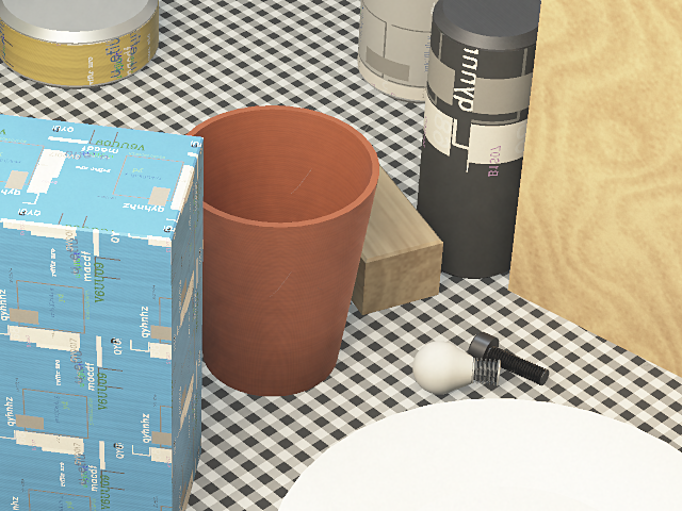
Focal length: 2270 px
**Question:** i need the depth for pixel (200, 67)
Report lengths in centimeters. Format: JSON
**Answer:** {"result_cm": 118.9}

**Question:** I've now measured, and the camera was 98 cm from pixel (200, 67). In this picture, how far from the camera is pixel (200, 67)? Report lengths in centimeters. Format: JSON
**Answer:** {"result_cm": 98}

